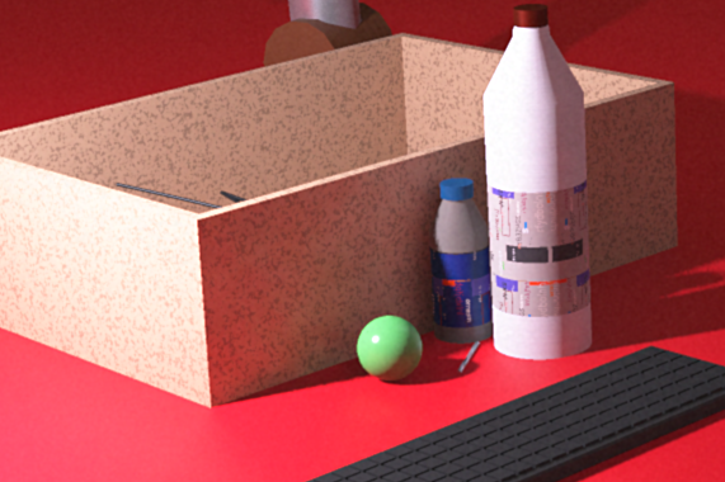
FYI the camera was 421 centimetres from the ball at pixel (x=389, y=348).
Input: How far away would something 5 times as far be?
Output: 2105 centimetres
